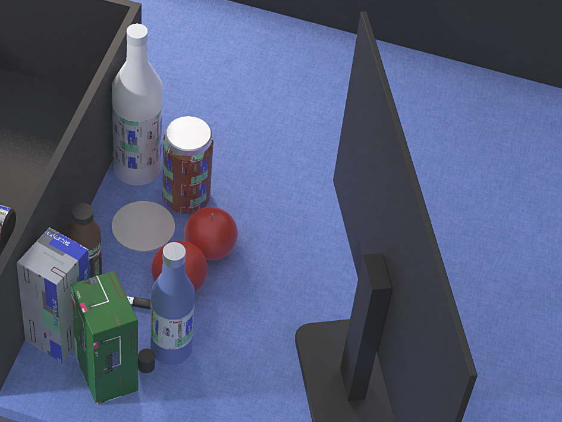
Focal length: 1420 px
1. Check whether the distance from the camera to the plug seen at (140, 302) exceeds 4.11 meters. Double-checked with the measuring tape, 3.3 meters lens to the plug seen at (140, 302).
Nope
